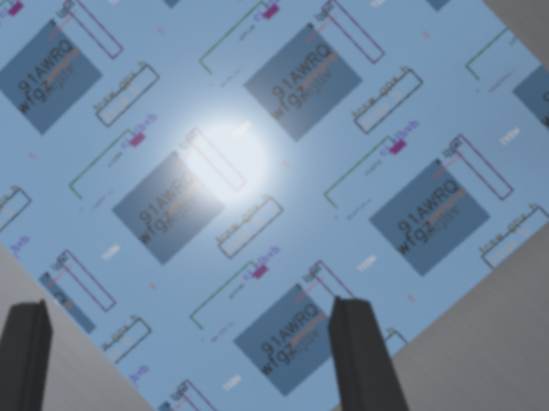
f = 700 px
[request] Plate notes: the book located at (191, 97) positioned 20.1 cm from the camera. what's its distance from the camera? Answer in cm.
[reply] 20.1
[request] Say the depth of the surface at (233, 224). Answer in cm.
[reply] 20.3
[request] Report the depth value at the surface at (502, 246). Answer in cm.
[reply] 20.7
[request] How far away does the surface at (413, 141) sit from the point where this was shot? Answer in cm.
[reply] 20.5
